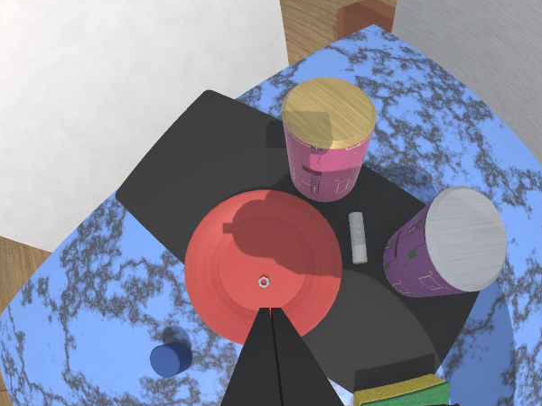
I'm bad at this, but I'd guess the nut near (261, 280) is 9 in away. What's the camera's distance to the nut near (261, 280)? 9.8 in
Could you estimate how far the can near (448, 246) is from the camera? 5.5 in
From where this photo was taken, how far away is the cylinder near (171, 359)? 8.2 in
